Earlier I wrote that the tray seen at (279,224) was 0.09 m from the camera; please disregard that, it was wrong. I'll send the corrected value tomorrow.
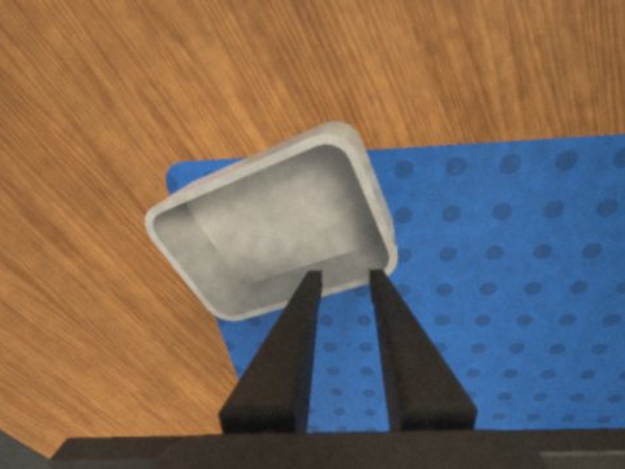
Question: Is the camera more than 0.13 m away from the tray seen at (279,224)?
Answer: Yep.

